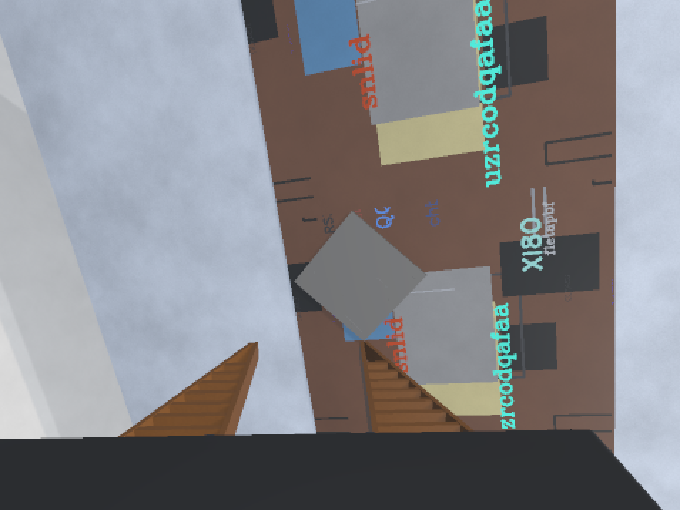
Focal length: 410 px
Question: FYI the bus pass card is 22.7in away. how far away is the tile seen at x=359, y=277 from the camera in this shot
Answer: 11.8in

